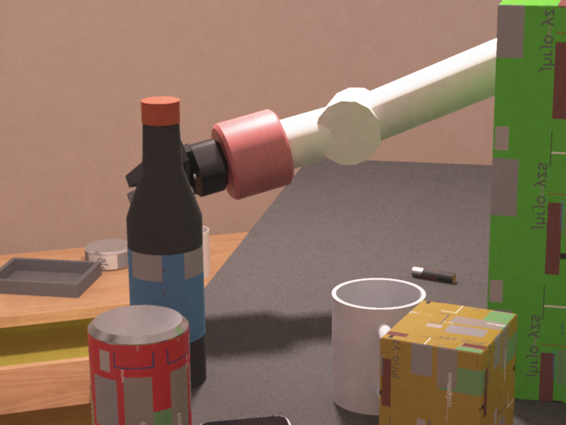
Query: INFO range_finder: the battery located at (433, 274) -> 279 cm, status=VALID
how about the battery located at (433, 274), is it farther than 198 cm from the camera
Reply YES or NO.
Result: YES
